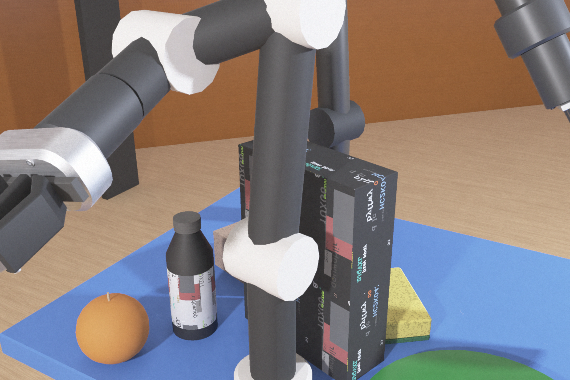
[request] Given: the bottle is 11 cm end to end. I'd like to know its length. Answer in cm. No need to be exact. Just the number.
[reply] 11
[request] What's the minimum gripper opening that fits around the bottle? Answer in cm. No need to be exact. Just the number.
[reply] 4
